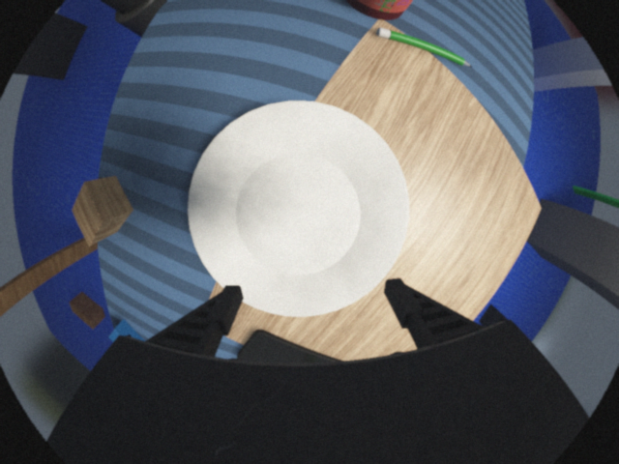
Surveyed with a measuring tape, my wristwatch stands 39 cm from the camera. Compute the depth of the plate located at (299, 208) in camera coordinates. 17.5 cm.
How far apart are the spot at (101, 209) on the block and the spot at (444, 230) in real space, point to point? 34.8 cm.
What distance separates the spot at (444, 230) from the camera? 19 cm.
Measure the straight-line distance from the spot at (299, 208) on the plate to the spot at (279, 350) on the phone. 17.1 cm.
